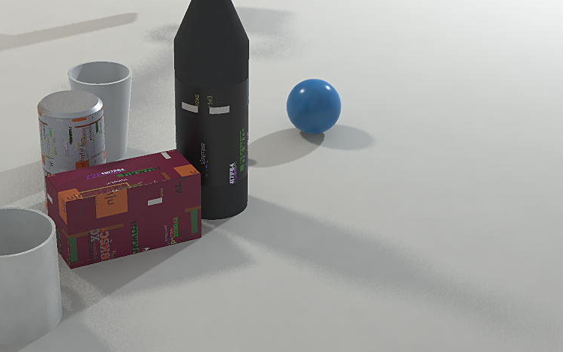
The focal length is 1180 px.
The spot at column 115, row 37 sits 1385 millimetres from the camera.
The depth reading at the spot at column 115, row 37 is 1385 millimetres.
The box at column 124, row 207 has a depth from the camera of 931 millimetres.
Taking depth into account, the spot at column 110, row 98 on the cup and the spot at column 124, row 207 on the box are 166 millimetres apart.
